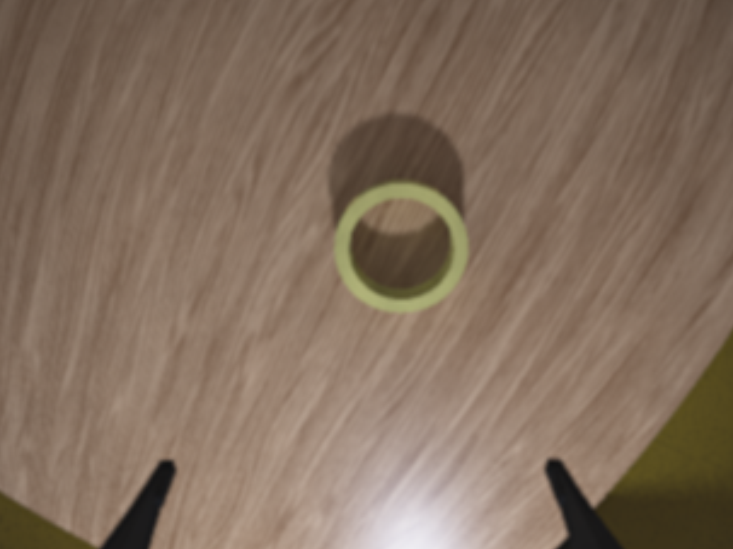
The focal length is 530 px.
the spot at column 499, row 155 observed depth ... 377 mm.
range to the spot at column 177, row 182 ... 391 mm.
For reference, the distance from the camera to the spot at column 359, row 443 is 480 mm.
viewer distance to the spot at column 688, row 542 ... 1653 mm.
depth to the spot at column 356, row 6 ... 362 mm.
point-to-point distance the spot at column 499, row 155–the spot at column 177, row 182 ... 257 mm.
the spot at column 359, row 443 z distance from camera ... 480 mm.
